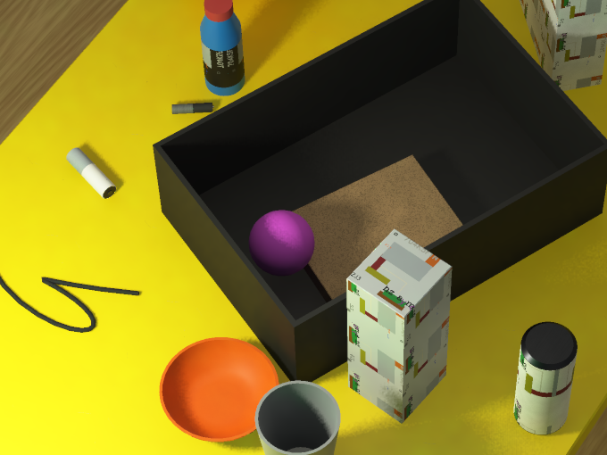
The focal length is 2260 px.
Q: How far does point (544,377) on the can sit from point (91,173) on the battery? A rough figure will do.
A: About 2 feet.
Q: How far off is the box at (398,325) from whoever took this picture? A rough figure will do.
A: About 7 feet.
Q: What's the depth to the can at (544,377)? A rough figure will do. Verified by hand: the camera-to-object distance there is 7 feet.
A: 7 feet.
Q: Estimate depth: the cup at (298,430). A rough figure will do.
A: About 7 feet.
